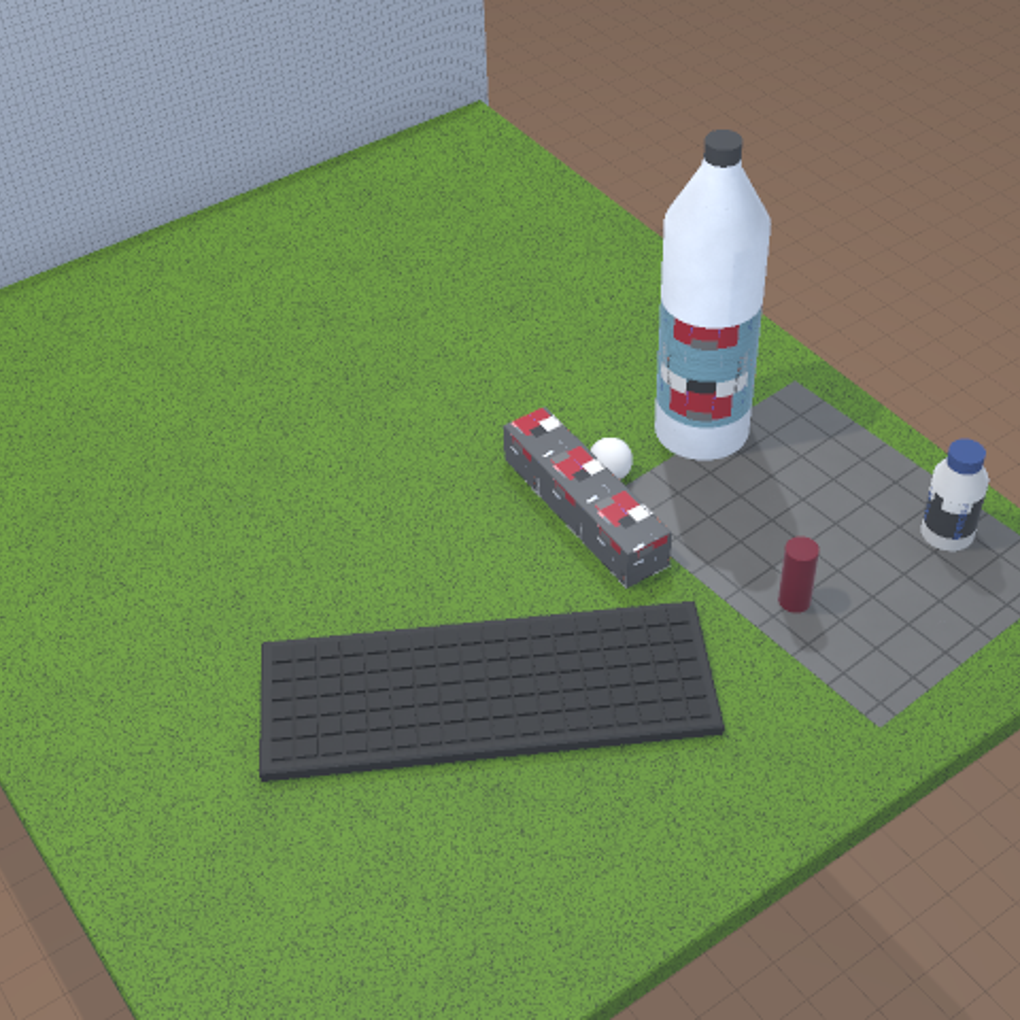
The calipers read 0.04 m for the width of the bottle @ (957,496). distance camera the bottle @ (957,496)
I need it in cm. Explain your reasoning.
True size = 4.0 cm, as given
Endpoints: (932, 488), (983, 501)
Size in the image = sqrt((983 - 932)^2 + (501 - 488)^2) = 53 px
Focal length: about 1570 px
Distance from the camera = focal length * true size / size in the image = 1570 * 4.0 / 53 = 118.5 cm
